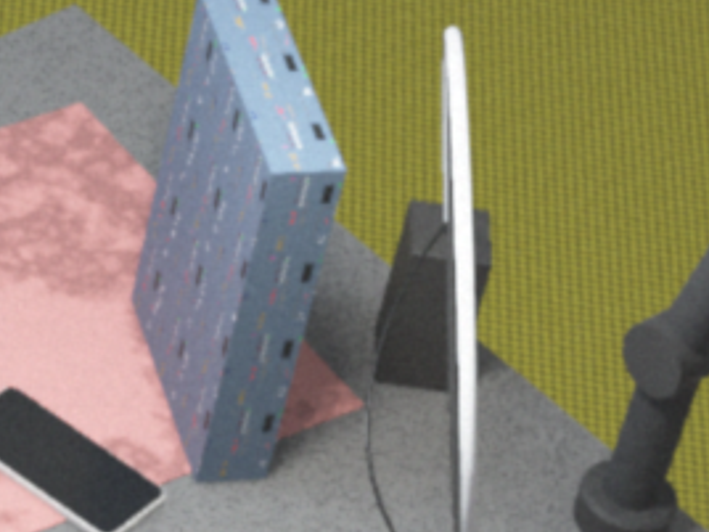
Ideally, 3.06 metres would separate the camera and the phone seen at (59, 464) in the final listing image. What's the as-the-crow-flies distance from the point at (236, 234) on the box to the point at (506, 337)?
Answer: Just about 1.58 metres.
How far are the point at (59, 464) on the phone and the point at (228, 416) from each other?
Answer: It's about 0.13 metres.
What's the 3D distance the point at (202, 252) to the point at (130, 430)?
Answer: Looks like 0.16 metres.
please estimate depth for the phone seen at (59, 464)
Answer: About 3.3 metres.
